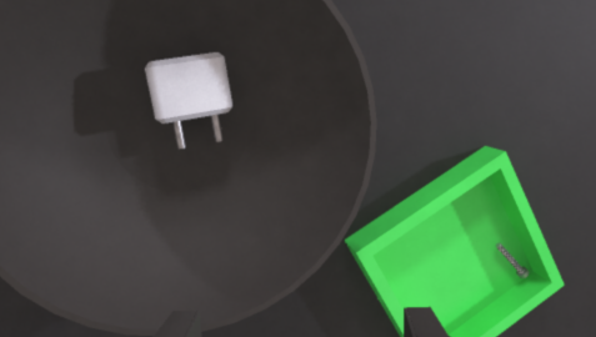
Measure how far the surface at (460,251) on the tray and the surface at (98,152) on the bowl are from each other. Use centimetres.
22.7 cm.
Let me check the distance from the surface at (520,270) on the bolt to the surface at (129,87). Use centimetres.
27.1 cm.
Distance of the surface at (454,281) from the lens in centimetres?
31.9 cm.
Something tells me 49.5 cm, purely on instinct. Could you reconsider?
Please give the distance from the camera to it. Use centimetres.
31.9 cm.
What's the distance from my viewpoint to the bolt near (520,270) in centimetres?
32.4 cm.
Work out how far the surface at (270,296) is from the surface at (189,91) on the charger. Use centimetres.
10.5 cm.
